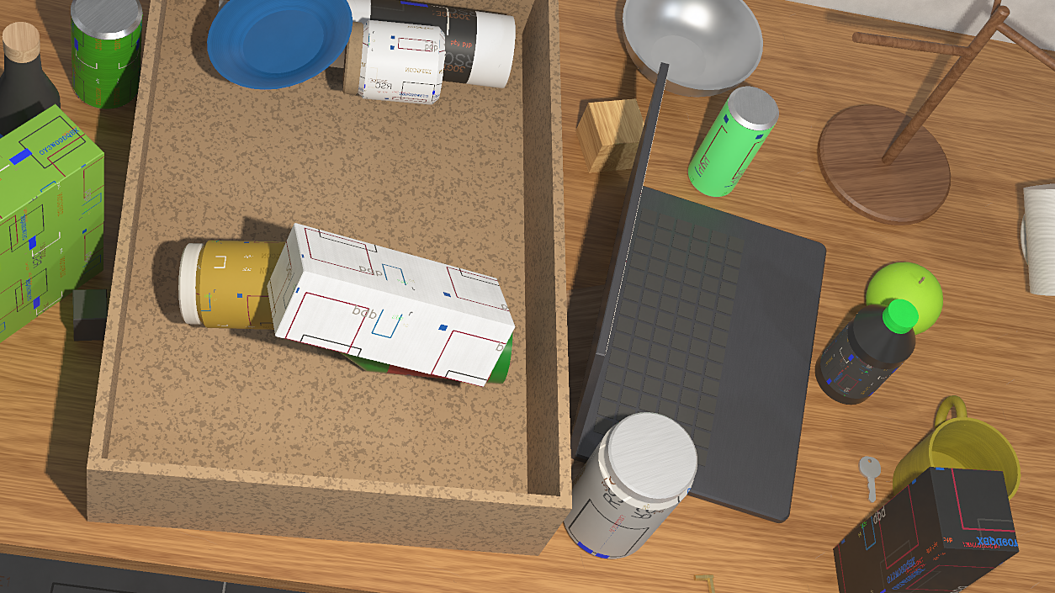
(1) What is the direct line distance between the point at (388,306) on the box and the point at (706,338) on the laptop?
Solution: 0.4 m
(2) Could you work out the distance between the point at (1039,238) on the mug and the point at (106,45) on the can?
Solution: 0.92 m
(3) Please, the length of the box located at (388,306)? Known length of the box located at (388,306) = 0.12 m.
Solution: 0.12 m
